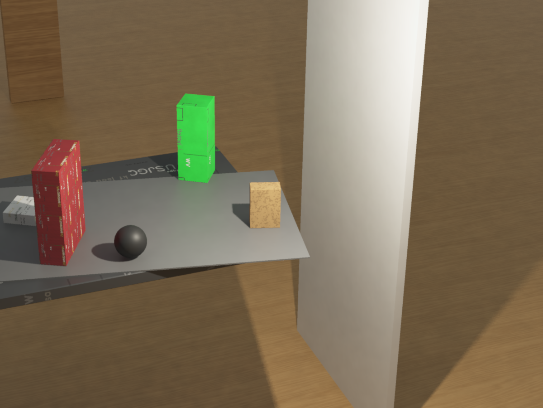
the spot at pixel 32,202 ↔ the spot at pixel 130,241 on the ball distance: 0.3 m
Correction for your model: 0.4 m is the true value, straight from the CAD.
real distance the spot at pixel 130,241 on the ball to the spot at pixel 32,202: 0.4 m
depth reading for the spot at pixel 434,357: 3.8 m
